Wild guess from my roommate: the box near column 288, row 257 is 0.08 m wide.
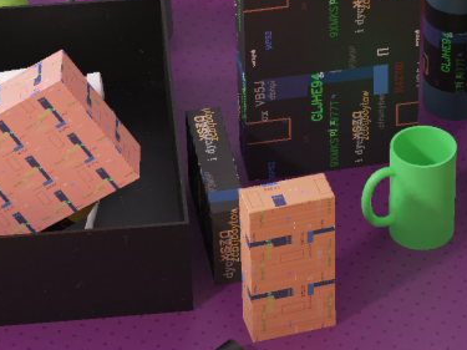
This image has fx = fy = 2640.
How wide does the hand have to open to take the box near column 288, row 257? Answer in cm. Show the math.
Depth ≈ 267.4 cm
Edge pixels: (242, 259), (334, 256)
Size in the image = √((334 - 242)² + (259 - 256)²) = 92 px
Real size = depth × size in the image / focal length = 267.4 × 92 / 2640 = 9.3 cm
